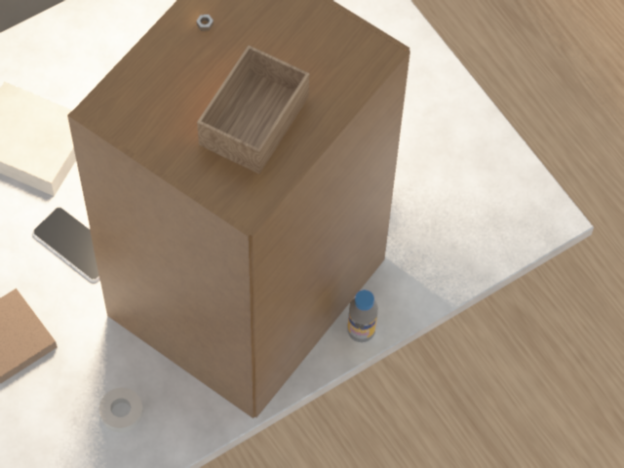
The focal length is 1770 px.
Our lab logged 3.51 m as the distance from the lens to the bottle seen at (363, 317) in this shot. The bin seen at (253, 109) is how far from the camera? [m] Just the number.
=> 2.93
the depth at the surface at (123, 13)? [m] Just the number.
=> 3.97
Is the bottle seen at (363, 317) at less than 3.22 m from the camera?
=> No
